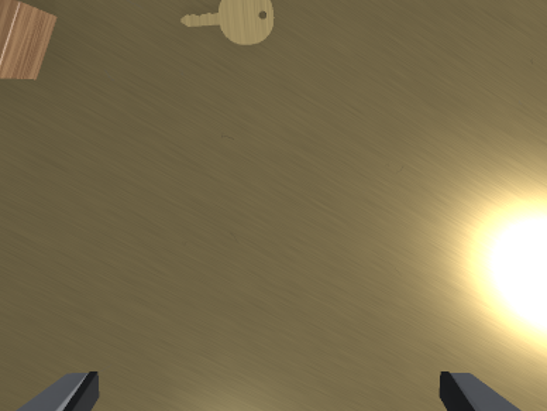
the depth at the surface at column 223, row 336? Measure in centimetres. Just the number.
30.7
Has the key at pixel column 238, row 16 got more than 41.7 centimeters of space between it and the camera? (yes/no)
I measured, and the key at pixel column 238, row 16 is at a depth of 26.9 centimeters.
No.
